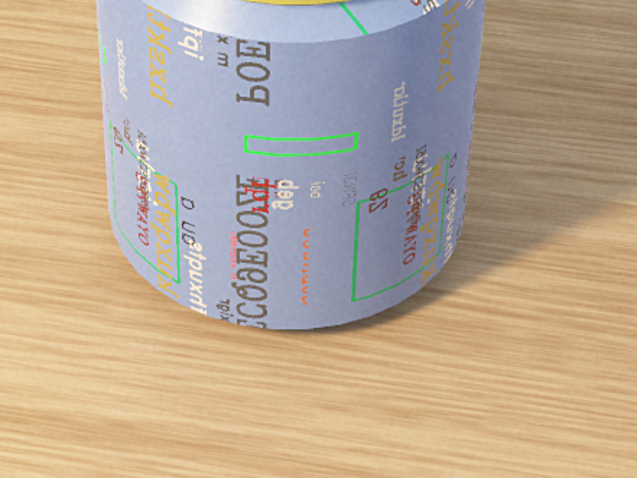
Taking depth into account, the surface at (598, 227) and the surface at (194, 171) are 11.4 cm apart.
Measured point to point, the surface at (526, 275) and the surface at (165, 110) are 10.6 cm apart.
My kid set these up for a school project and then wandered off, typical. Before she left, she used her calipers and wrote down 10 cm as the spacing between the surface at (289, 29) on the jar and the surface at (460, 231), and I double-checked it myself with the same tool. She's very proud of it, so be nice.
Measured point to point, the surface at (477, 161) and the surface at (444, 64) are 9 cm apart.
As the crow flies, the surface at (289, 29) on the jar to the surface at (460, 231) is 10 cm.
